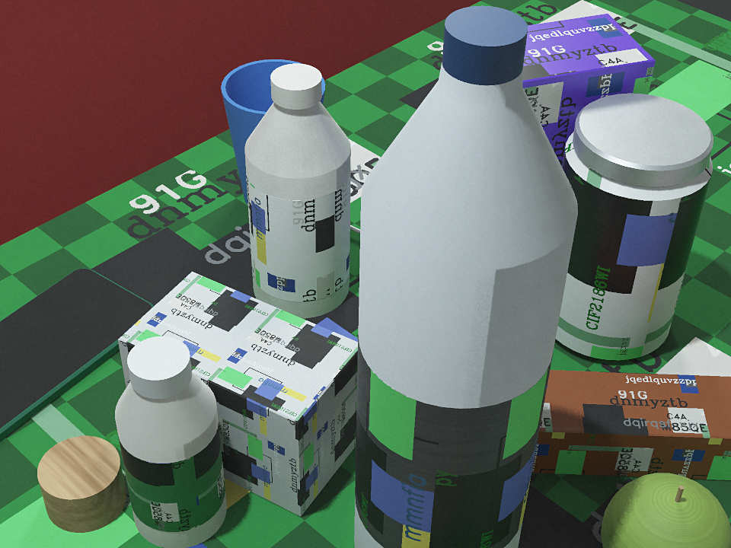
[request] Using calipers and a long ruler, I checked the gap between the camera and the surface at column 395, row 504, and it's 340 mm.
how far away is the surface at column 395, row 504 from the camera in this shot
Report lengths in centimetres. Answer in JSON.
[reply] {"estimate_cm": 34}
